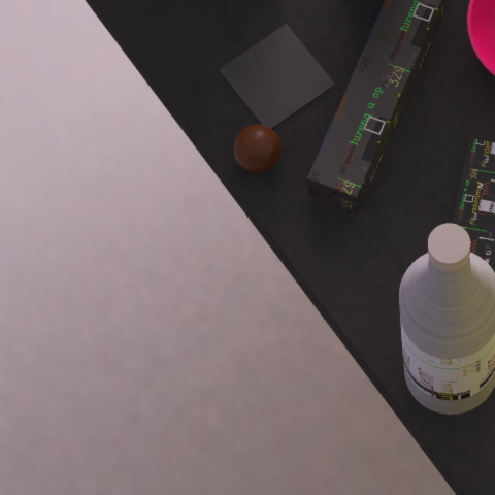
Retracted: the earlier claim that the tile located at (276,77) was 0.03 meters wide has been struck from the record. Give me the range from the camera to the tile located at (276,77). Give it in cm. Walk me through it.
Physical size ≈ 7.0 cm
Opposite edges: (243, 100), (310, 54)
Size in pixels = √((310 − 243)² + (100 − 54)²) = 81 px
Focal length ≈ 2580 px
Depth = focal length × physical size ÷ size in pixels = 2580 × 7.0 ÷ 81 = 223.0 cm
